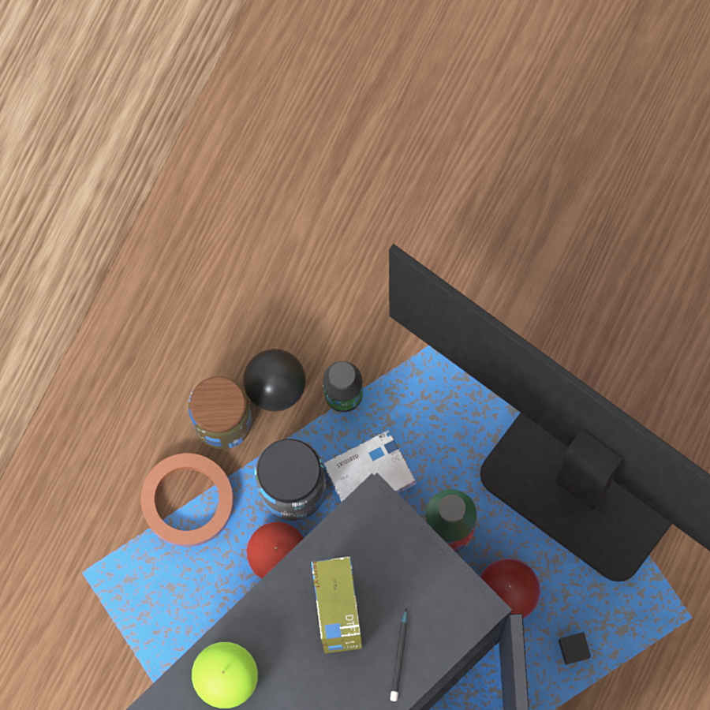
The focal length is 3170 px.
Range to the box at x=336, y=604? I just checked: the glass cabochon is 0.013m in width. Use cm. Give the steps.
Physical size ≈ 4.0 cm
Edge pixels: (317, 607), (356, 602)
Apparent size = √((356 - 317)² + (607 - 602)²) = 39 px
Depth = focal length · physical size / apparent size = 3170 · 4.0 / 39 = 325.1 cm
